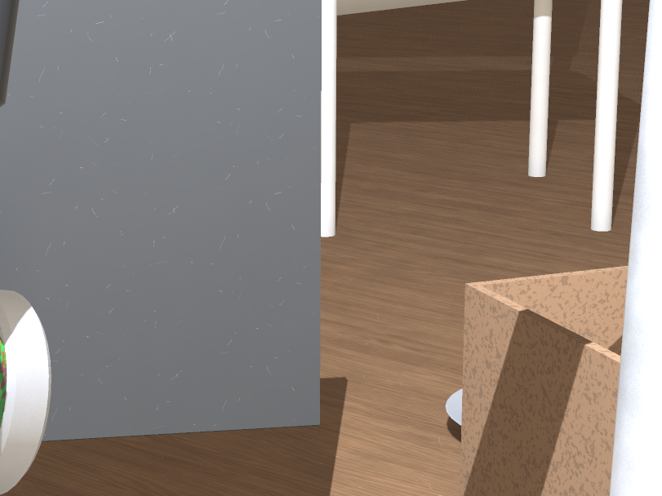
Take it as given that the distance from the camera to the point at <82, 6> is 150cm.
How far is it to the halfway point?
75cm

